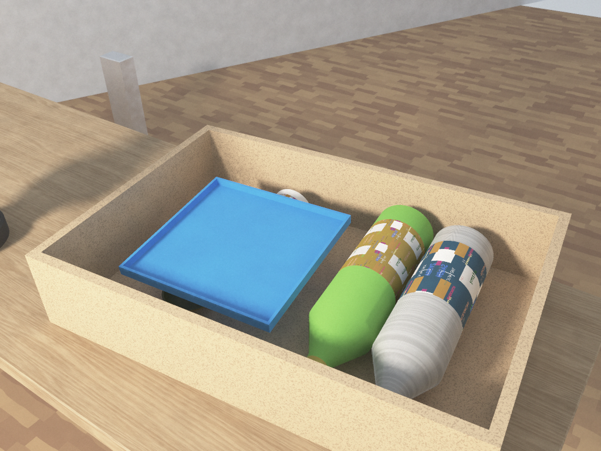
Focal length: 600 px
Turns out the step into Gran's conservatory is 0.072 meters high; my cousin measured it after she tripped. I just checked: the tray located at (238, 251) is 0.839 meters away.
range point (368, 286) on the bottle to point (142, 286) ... 0.346 meters.
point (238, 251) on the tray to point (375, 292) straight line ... 0.205 meters.
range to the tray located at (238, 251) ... 0.839 meters.
